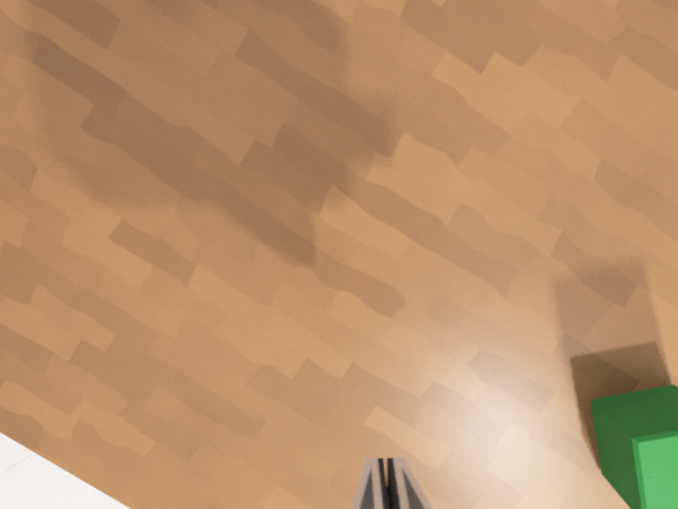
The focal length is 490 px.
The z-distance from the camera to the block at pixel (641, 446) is 17.8 cm.
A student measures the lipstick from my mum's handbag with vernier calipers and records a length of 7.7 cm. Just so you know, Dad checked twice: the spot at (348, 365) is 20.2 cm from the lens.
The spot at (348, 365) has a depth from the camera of 20.2 cm.
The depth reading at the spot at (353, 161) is 19 cm.
